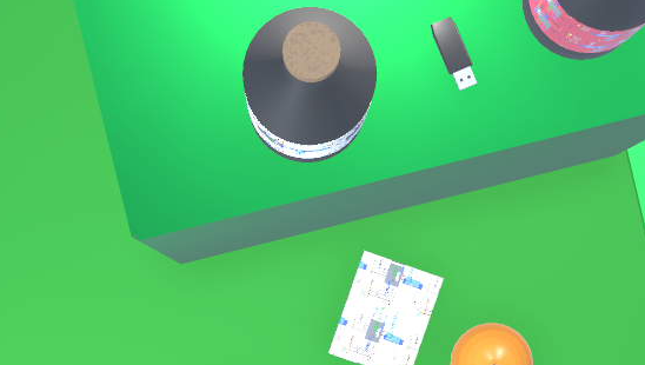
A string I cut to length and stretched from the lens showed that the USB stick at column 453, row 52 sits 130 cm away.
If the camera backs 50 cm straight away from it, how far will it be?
It works out to 180 cm.
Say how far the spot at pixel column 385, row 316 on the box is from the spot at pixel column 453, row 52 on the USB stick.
I get 52 cm.
